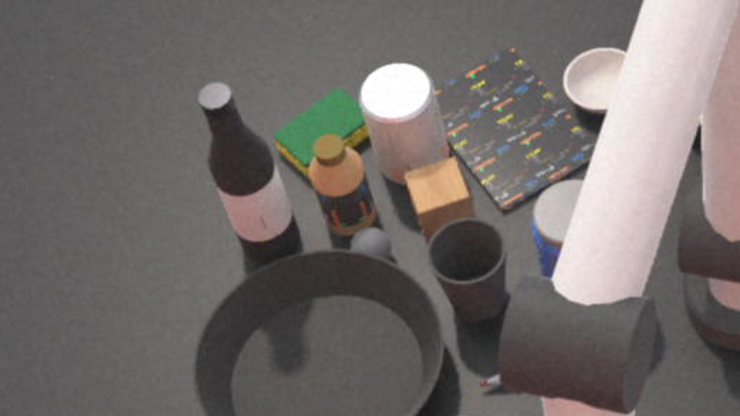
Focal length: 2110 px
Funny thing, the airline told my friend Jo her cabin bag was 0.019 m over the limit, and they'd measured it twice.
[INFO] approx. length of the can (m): 0.1
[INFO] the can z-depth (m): 2
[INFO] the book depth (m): 2.1
